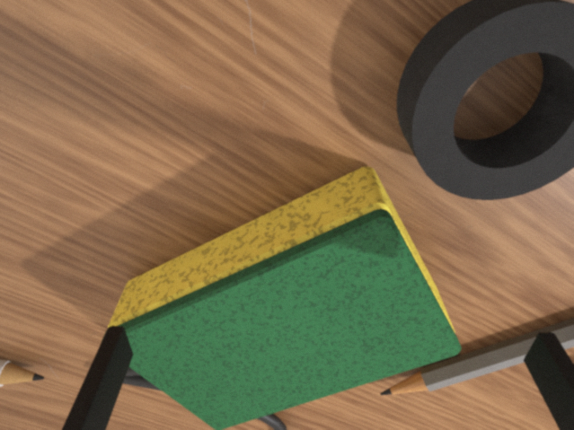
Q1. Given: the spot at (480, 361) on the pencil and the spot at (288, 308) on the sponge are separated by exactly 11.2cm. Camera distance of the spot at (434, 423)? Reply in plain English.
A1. Seen from the camera, the spot at (434, 423) lies at a depth of 23.8cm.

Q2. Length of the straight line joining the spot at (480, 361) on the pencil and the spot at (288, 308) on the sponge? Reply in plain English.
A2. A straight line from the spot at (480, 361) on the pencil to the spot at (288, 308) on the sponge would be 11.2cm long.

